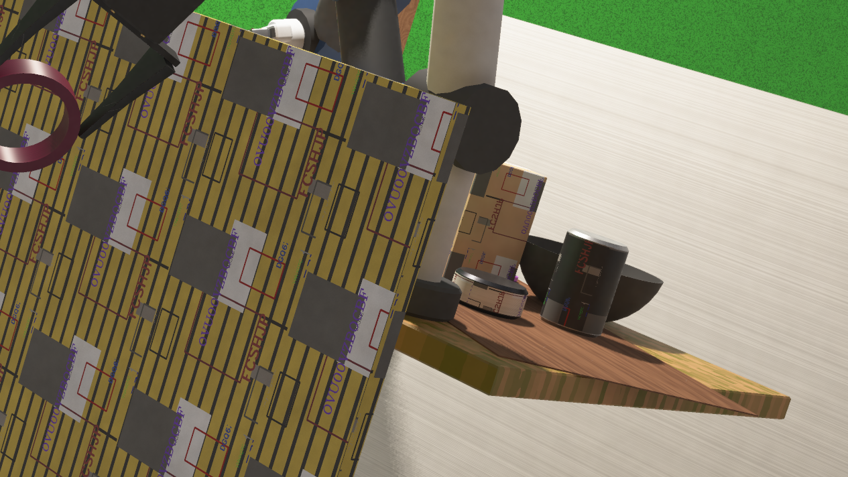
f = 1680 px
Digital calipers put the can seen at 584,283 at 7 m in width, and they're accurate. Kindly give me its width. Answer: It looks closer to 7 centimetres, so I'd double-check that 7 m.
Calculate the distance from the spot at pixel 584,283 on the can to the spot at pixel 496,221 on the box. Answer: Around 17 centimetres.
